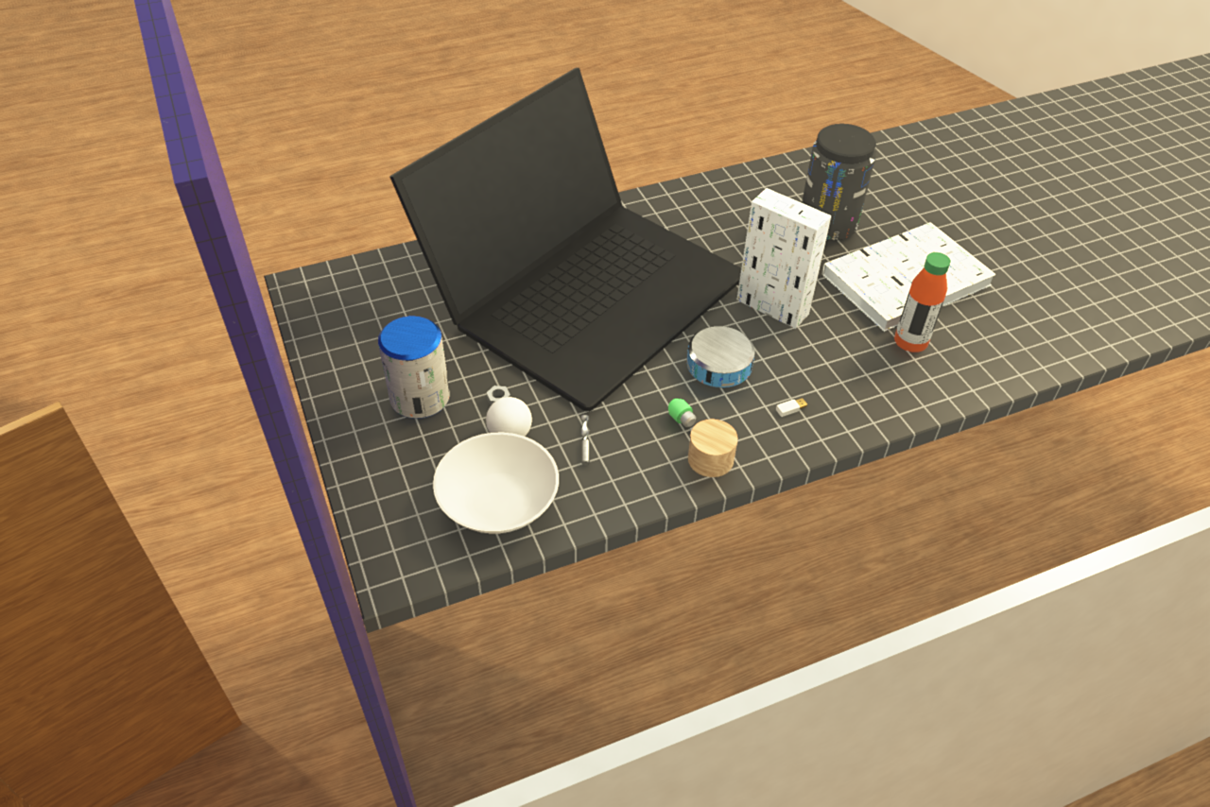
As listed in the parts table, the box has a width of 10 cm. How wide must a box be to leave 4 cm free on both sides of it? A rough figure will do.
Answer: 18 cm
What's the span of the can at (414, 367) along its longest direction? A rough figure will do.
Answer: About 12 cm
